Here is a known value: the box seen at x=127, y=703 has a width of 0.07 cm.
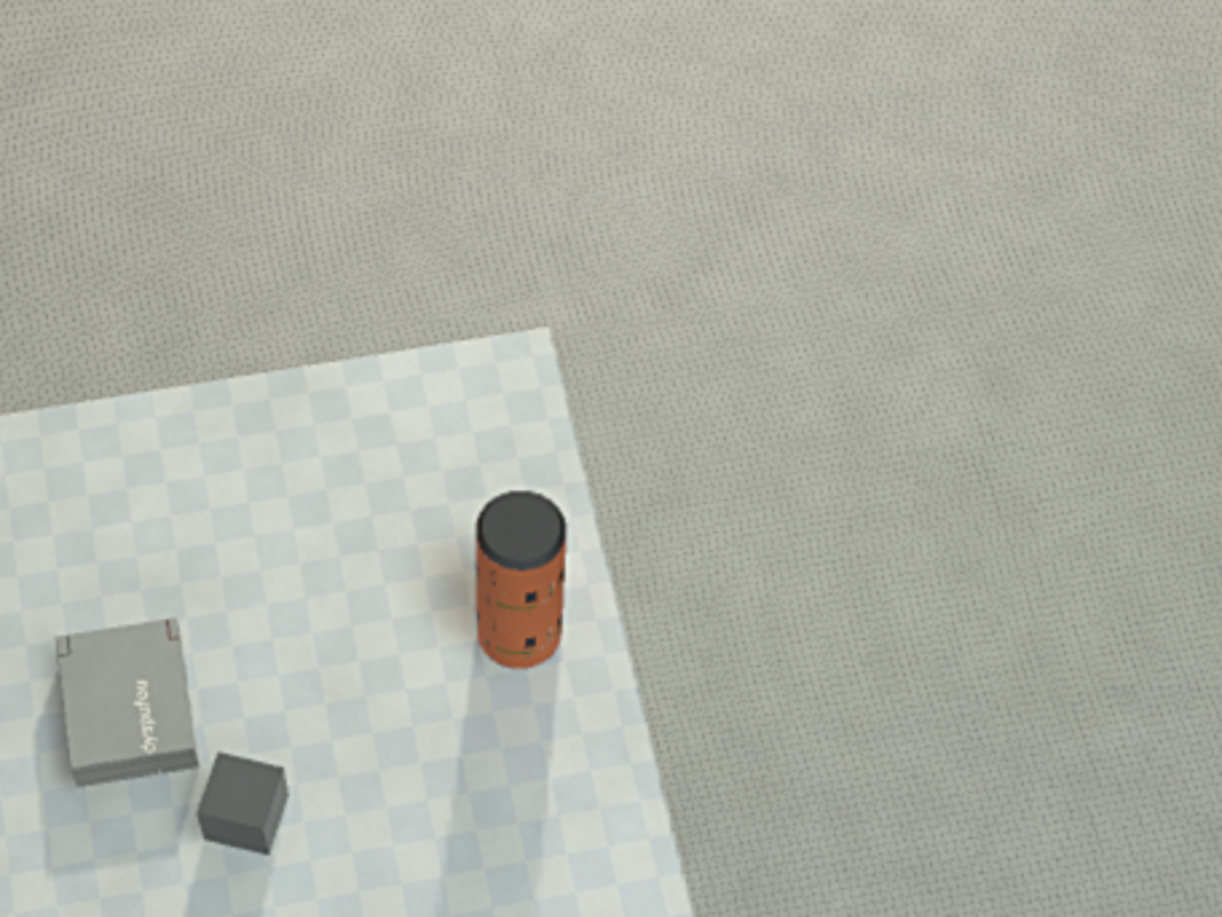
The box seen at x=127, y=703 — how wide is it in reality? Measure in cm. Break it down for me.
0.07 cm can't be right, so I'll go by the picture.
Depth ≈ 151.6 cm
Edge pixels: (65, 711), (189, 693)
Span in the image = √((189 − 65)² + (711 − 693)²) = 125 px
Focal length ≈ 2530 px
Physical span = depth × span in the image / focal length = 151.6 × 125 / 2530 = 7.5 cm
